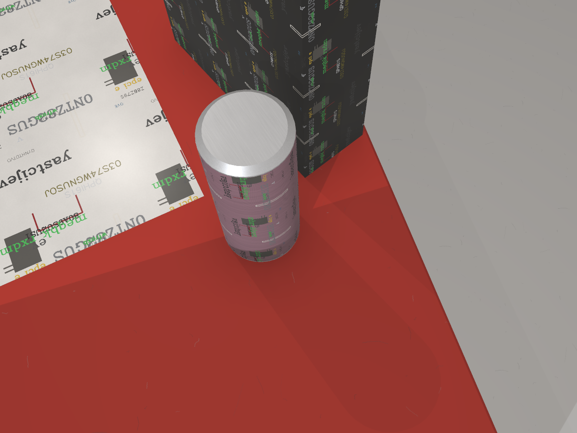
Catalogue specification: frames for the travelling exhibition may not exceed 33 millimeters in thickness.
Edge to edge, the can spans 51 millimeters.
